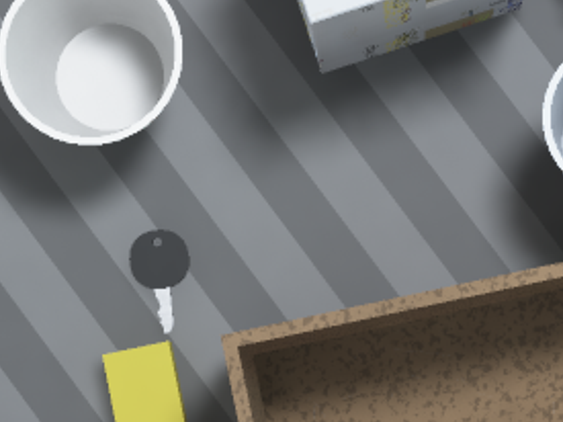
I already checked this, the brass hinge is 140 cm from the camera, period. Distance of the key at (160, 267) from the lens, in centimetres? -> about 131 cm
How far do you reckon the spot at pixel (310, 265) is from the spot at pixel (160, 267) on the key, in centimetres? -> about 6 cm
